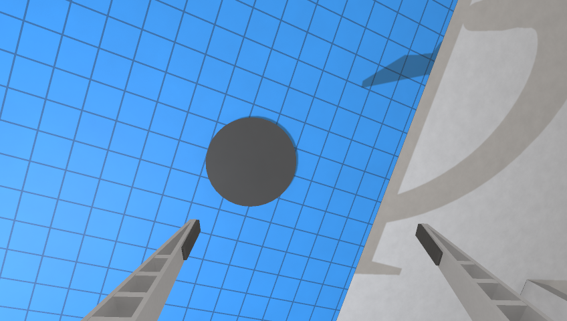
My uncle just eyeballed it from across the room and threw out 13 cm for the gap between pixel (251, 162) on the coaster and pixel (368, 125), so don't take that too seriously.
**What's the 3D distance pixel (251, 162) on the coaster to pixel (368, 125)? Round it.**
About 15 cm

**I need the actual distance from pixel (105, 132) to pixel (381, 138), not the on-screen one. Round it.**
About 31 cm

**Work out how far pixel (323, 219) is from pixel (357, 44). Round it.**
About 22 cm

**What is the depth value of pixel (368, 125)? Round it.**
About 33 cm

